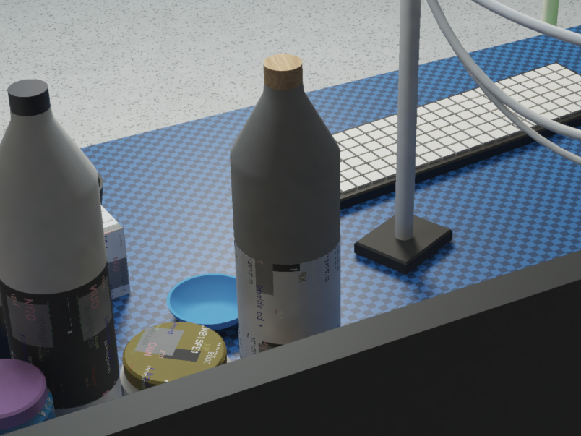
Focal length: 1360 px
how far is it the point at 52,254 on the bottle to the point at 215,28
Approximately 280.2 cm.
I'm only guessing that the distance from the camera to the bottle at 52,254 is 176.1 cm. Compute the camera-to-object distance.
Approximately 103.8 cm.
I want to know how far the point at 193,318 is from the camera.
Approximately 128.1 cm.
